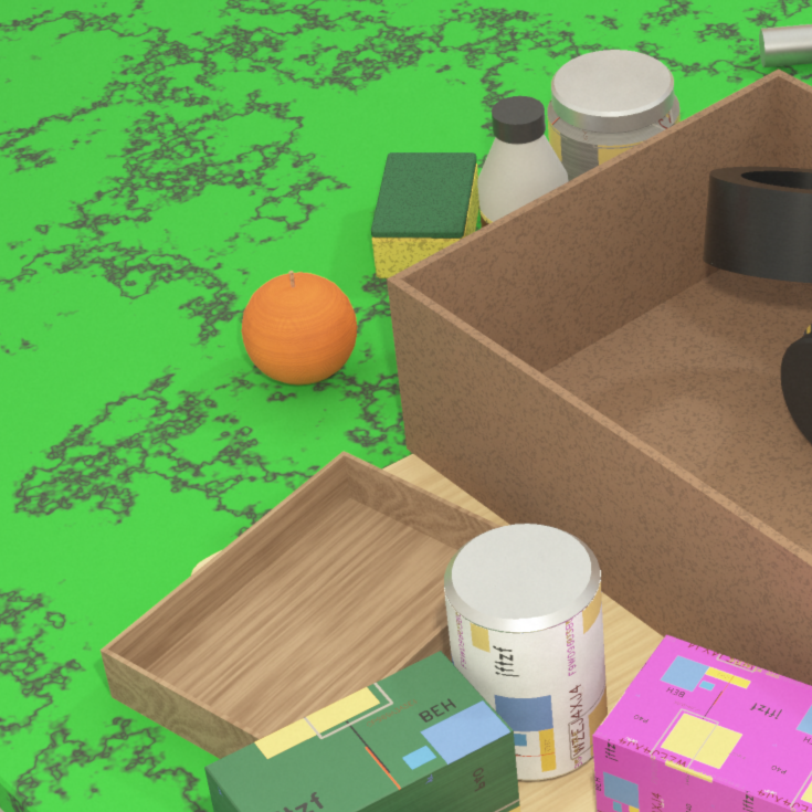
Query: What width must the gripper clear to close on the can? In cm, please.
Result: 7.2 centimetres.
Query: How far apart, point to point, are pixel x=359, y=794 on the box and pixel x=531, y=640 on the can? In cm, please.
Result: 10.7 centimetres.
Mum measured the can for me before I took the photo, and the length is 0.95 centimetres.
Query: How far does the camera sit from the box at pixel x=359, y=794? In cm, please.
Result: 108.8 centimetres.
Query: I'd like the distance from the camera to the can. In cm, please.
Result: 112.3 centimetres.
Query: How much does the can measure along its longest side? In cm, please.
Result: That 0.95 centimetres doesn't fit this picture. I'd estimate 12.6 centimetres.
